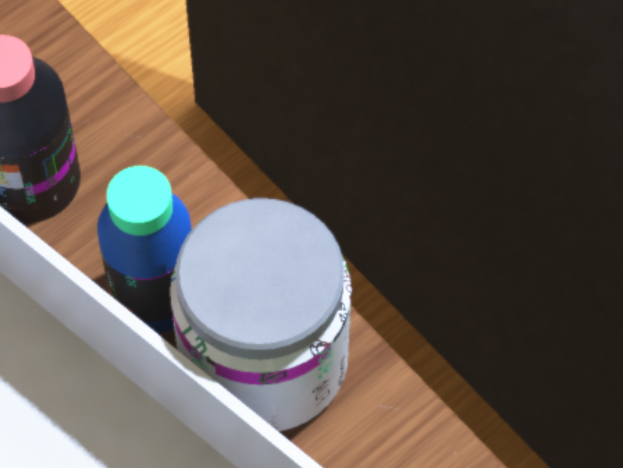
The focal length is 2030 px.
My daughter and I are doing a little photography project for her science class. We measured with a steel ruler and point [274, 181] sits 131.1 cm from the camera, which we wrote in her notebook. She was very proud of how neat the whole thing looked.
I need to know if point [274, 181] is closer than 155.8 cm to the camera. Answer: yes
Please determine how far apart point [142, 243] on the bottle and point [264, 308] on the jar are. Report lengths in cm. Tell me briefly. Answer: It comes to 5.1 cm.
